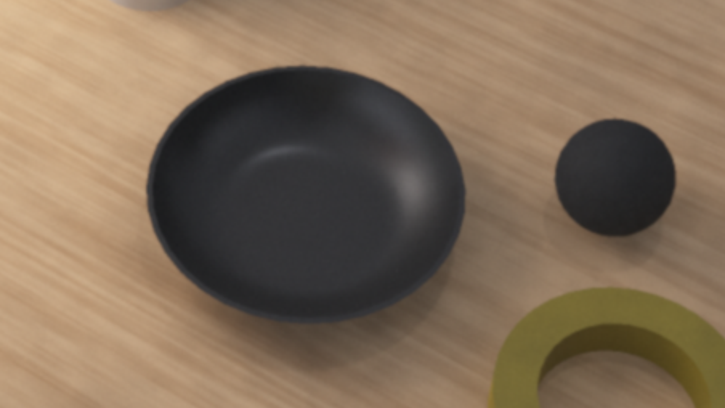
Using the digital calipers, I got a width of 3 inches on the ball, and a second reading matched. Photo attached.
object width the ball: 3 inches
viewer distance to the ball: 48 inches
